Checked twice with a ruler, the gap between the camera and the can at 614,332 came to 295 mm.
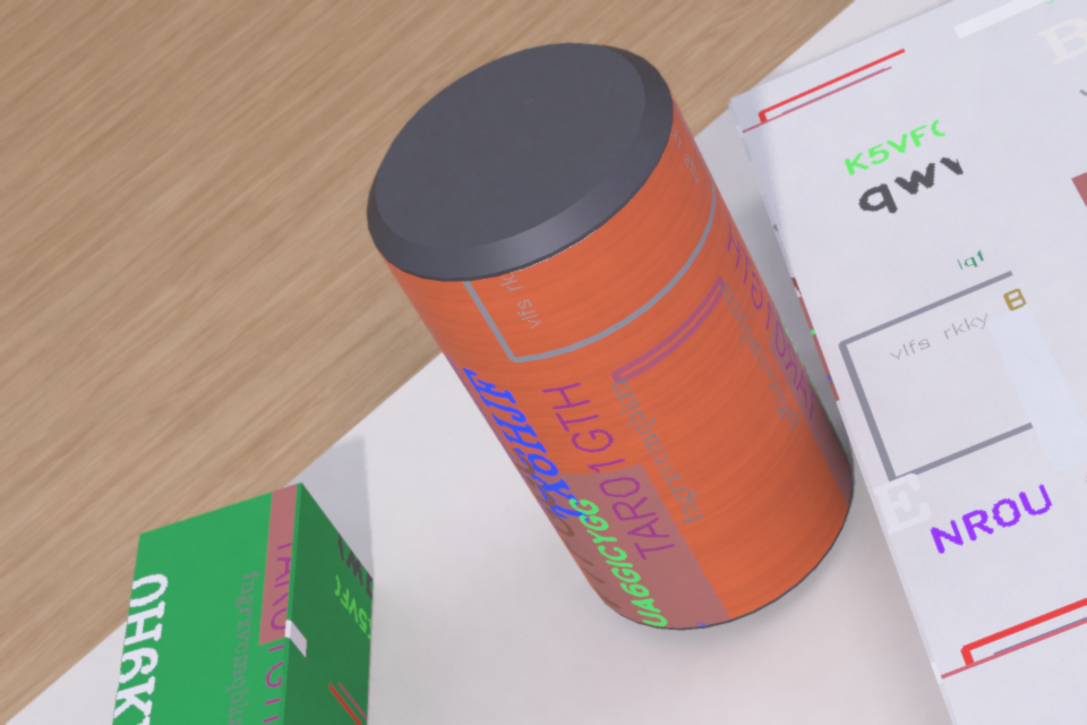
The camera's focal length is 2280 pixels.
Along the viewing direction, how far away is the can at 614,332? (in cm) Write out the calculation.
Distance ≈ 29.5 cm, as given
Answer: 29.5 cm
